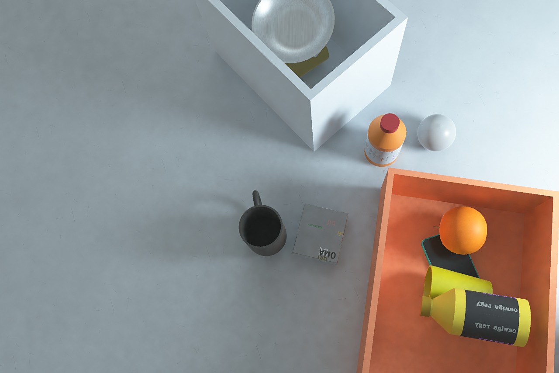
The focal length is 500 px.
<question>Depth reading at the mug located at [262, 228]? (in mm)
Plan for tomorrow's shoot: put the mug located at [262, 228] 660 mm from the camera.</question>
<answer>About 912 mm</answer>
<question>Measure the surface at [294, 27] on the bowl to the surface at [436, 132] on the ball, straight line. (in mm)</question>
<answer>About 305 mm</answer>
